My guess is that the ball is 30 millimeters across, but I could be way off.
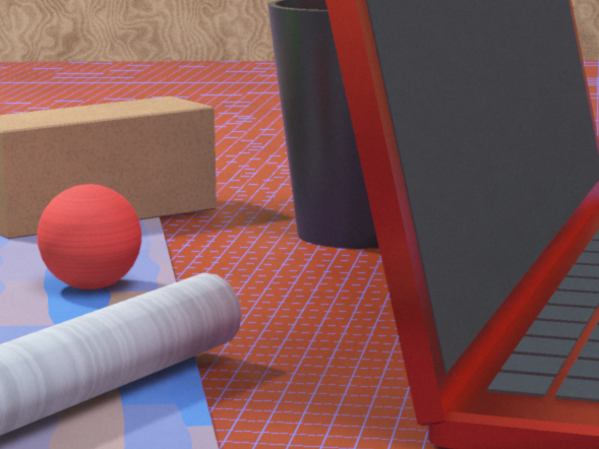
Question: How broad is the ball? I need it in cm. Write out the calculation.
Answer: Distance ≈ 63.7 cm
Endpoints: (37, 237), (140, 237)
Span in pixels = 140 - 37 = 103 px
Focal length ≈ 1710 px
Real span = distance × span in pixels / focal length = 63.7 × 103 / 1710 = 3.8 cm
